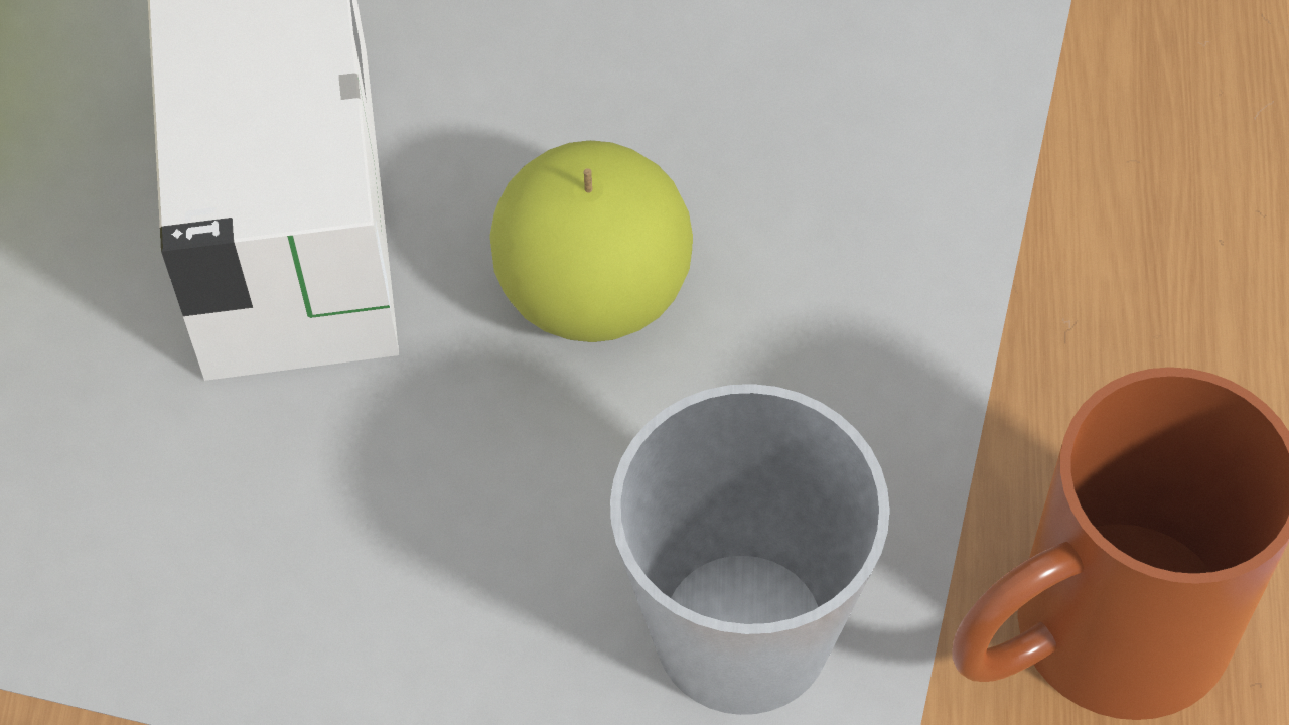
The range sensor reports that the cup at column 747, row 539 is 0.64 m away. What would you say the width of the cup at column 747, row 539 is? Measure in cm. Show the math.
Distance from the camera = 64.0 cm (your figure)
Endpoints: (614, 478), (855, 601)
Span in pixels = sqrt((855 - 614)^2 + (601 - 478)^2) = 271 px
Focal length ≈ 2460 px
Real span = distance from the camera * span in pixels / focal length = 64.0 * 271 / 2460 = 7.1 cm
